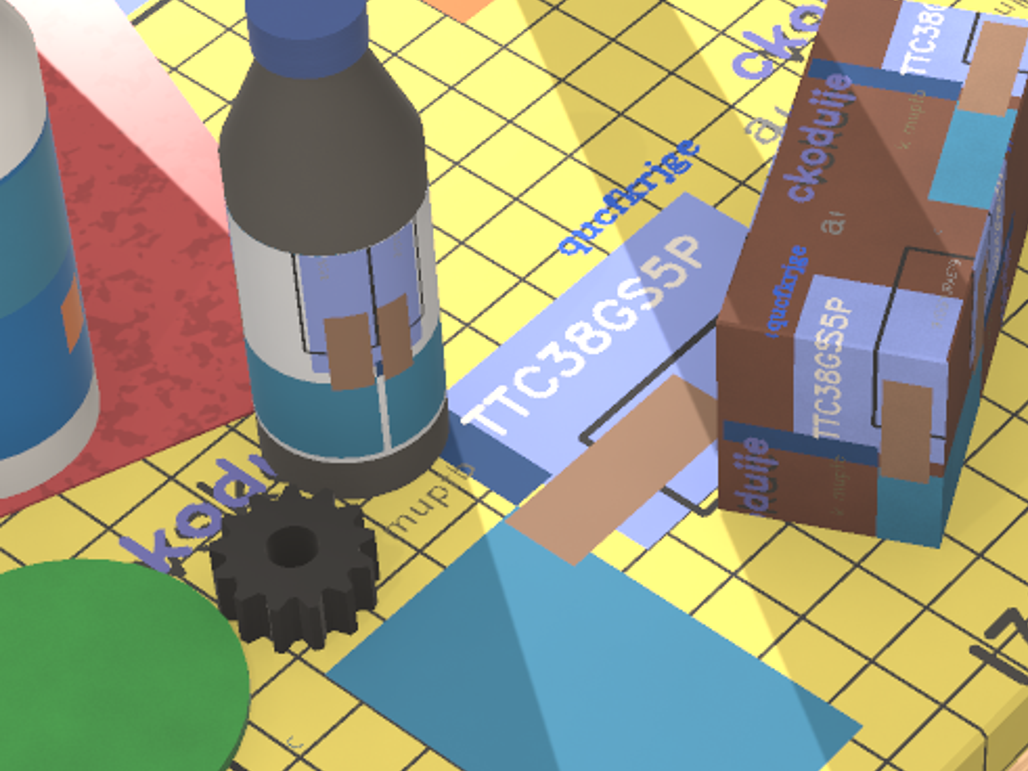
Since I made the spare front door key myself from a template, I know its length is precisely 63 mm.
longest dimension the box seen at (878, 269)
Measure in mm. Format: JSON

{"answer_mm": 152}

